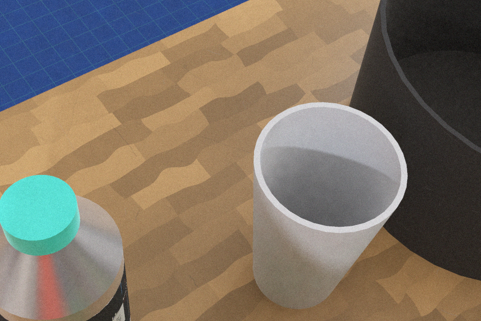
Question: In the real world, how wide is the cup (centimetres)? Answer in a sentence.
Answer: I'd put it at 6.9 centimetres.

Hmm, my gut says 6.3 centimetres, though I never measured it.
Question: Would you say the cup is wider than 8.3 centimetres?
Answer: No

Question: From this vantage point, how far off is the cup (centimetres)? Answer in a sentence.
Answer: It's roughly 40.3 centimetres from the lens.

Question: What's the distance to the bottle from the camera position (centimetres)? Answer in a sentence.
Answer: I'd estimate 29 centimetres.

